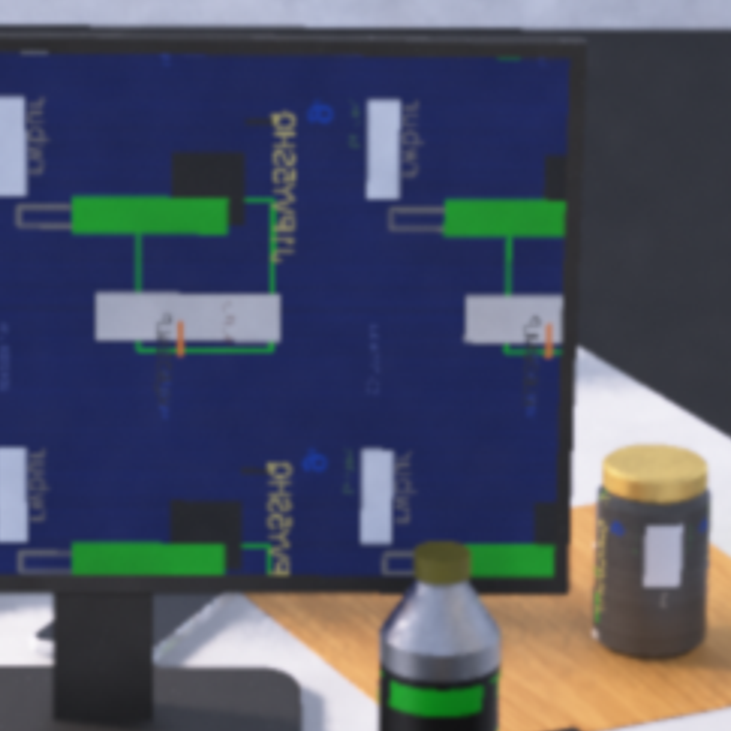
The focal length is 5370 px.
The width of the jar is 0.2ft.
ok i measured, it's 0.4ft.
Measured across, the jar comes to 0.4ft.
